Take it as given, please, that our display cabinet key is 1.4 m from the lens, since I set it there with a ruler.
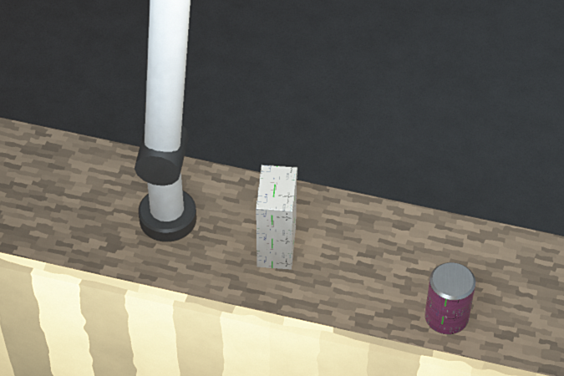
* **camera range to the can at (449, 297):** 2.3 m
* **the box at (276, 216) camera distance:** 2.4 m
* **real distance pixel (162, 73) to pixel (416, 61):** 1.5 m
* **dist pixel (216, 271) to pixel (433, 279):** 0.4 m
